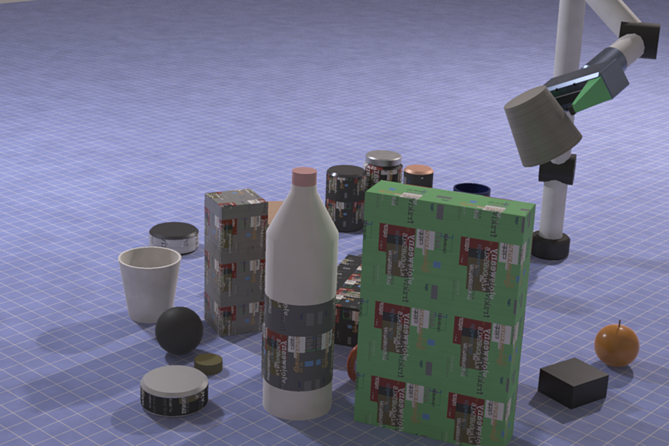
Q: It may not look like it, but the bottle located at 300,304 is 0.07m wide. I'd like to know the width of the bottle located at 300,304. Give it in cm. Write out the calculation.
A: Physical span = 7.0 cm (from the question)
Answer: 7.0 cm
